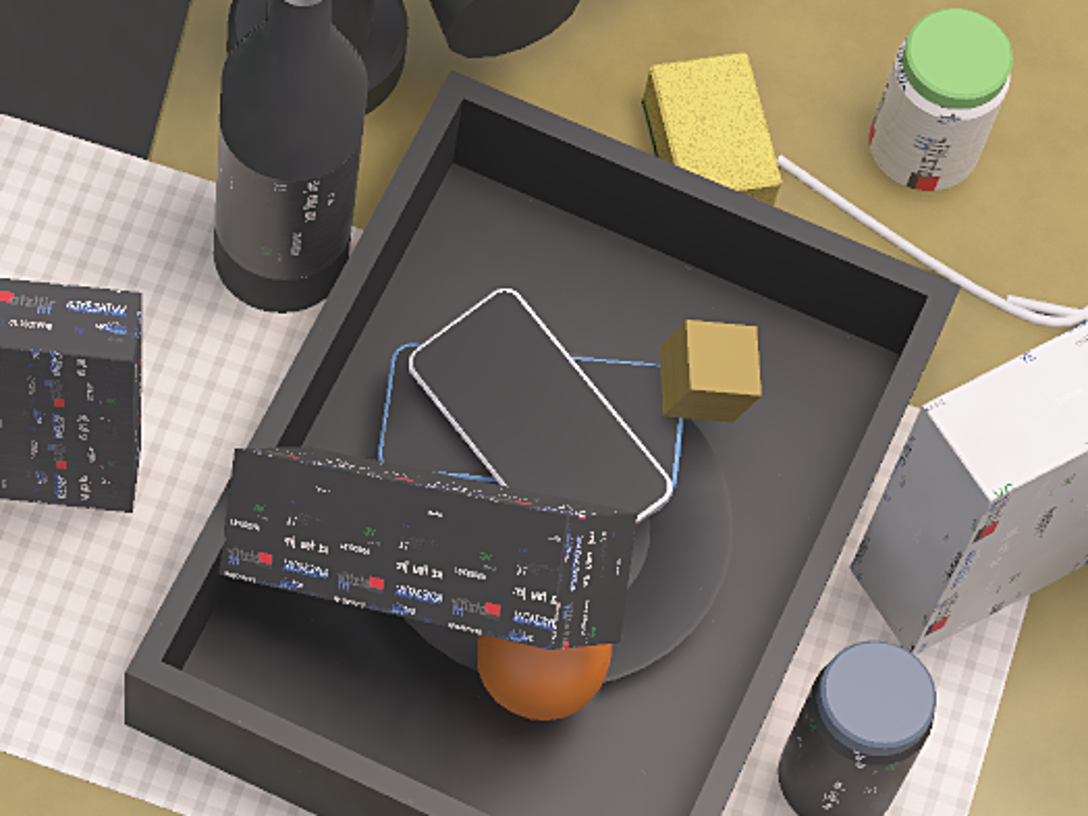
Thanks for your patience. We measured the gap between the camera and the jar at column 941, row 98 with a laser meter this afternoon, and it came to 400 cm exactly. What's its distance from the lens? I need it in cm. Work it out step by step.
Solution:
Depth: about 400.0 cm (given)
There's nothing to calculate: the depth is 400.0 cm.
